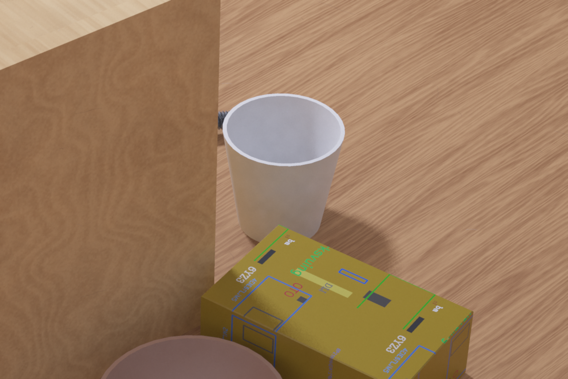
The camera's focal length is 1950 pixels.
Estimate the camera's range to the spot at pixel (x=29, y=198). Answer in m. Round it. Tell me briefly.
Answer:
The camera is 1.2 m from the spot at pixel (x=29, y=198).
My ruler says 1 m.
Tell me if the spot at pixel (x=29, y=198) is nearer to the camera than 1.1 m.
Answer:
Yes
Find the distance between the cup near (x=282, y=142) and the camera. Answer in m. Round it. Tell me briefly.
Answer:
1.2 m from the camera.
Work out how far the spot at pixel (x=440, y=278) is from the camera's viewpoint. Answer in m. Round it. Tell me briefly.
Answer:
1.2 m from the camera.
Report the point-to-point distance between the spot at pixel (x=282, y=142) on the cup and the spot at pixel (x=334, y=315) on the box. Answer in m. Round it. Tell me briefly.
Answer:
It comes to 0.2 m.
